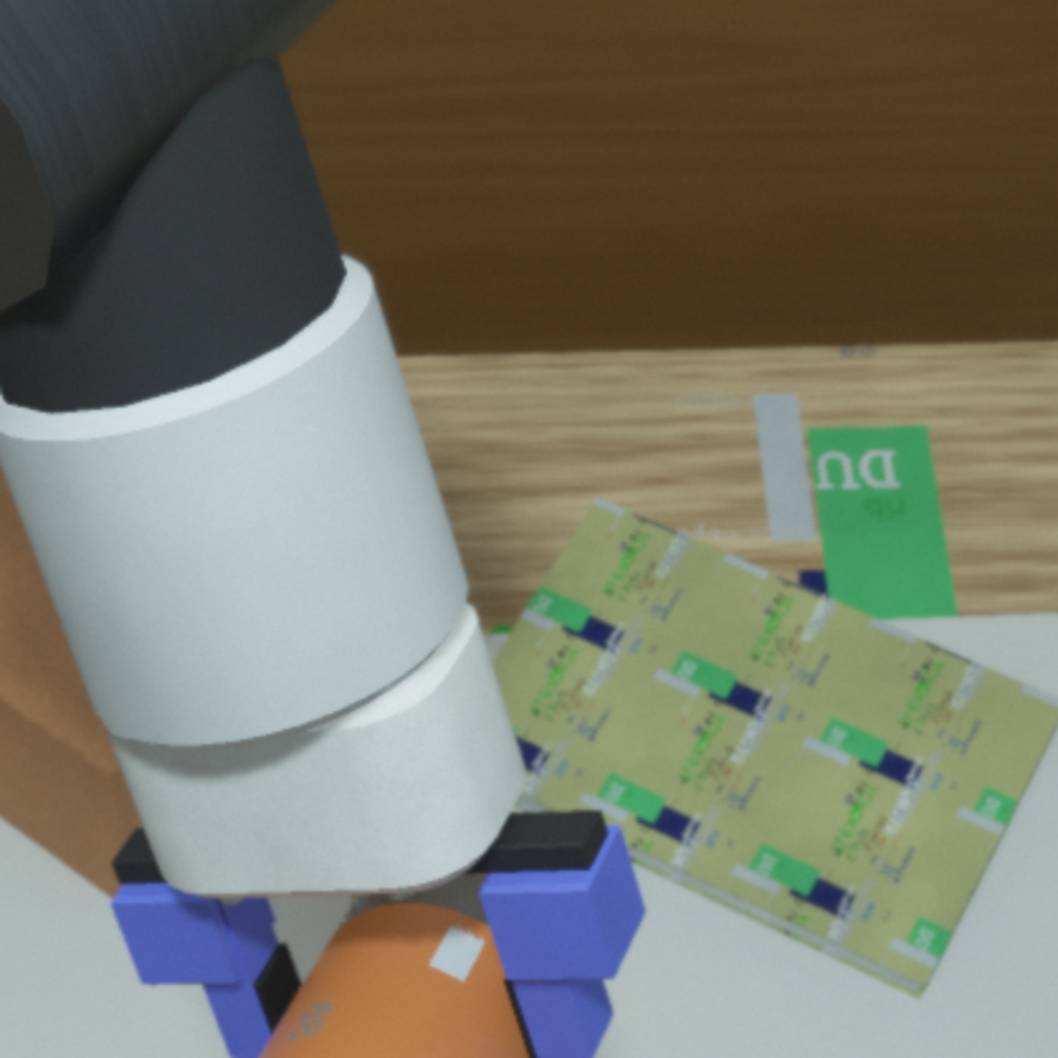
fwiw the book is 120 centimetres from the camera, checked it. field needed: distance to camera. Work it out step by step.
Distance = 120.0 cm (your figure)
So the depth is 120.0 cm.
